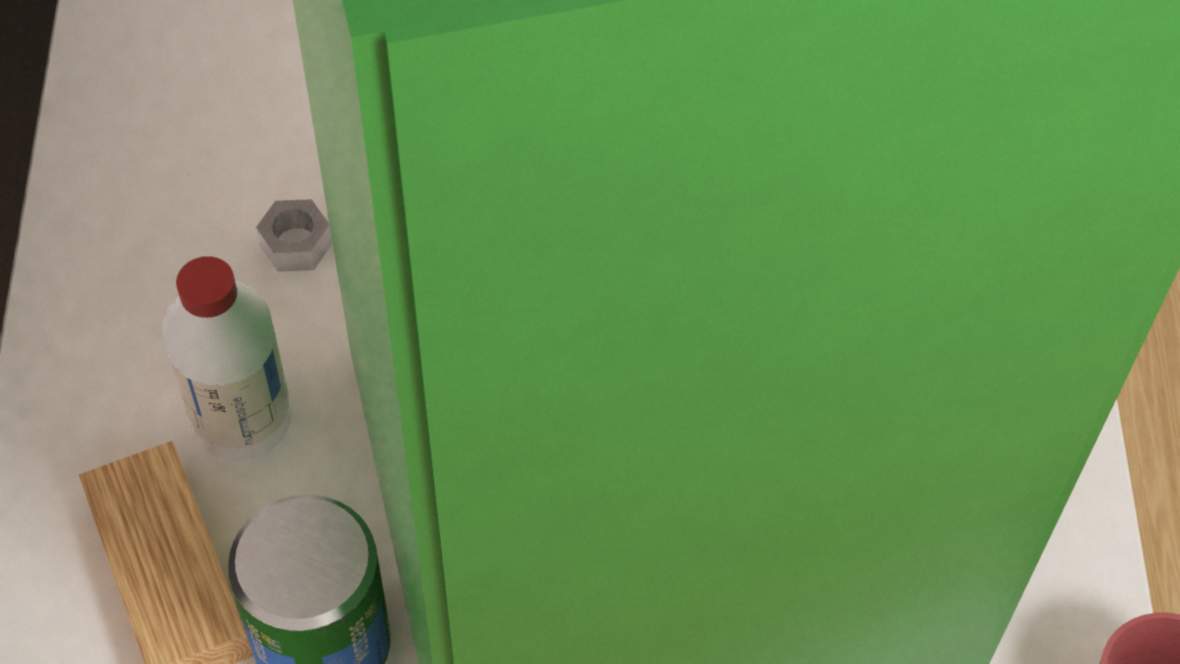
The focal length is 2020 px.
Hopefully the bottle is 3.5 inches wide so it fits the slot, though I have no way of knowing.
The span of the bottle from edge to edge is 2.2 inches.
